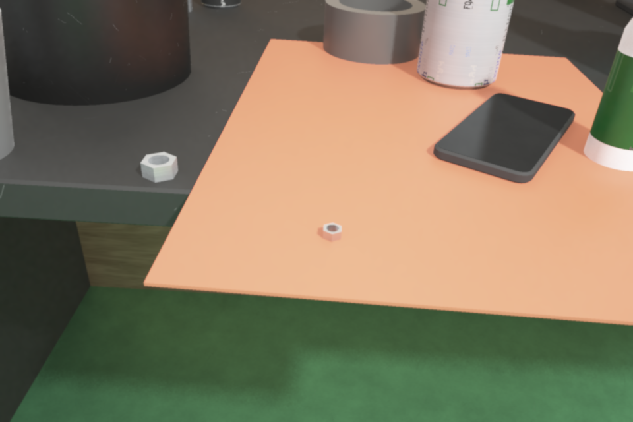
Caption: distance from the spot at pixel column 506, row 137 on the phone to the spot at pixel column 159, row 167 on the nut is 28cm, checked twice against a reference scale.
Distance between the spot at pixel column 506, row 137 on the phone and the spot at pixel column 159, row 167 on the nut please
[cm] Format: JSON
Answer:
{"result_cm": 28}
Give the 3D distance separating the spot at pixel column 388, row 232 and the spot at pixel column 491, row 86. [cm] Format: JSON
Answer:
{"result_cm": 32.1}
